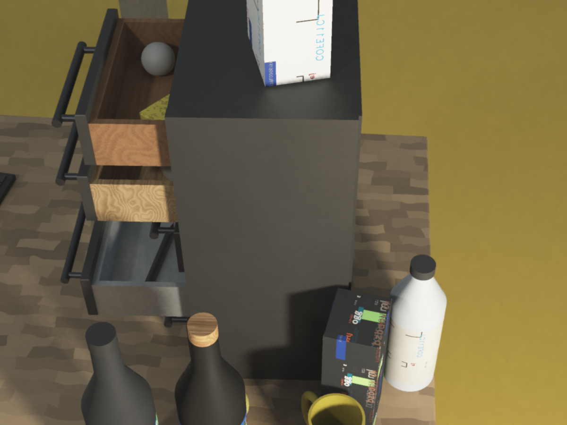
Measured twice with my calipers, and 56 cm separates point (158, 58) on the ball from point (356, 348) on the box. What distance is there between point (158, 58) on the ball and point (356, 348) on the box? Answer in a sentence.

Measured point to point, point (158, 58) on the ball and point (356, 348) on the box are 56 cm apart.

